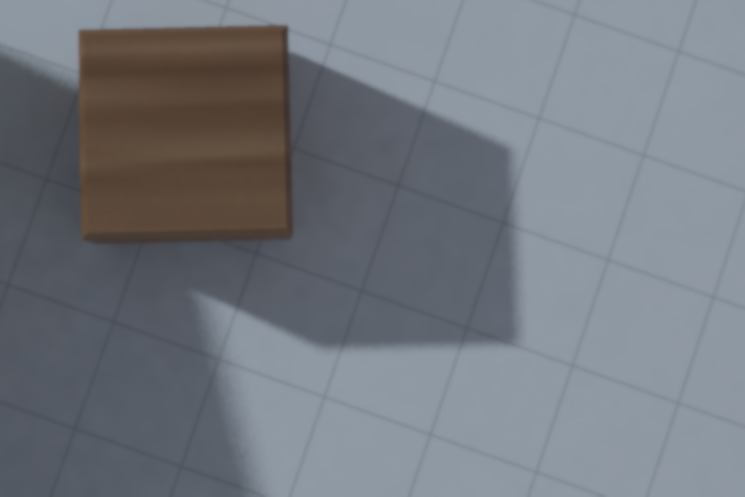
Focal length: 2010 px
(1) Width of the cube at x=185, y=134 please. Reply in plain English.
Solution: I'd put it at 28 millimetres.
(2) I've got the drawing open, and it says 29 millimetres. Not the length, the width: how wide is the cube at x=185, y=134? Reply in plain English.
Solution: 29 millimetres wide.
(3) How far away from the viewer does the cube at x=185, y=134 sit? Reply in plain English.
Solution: 277 millimetres from the camera.
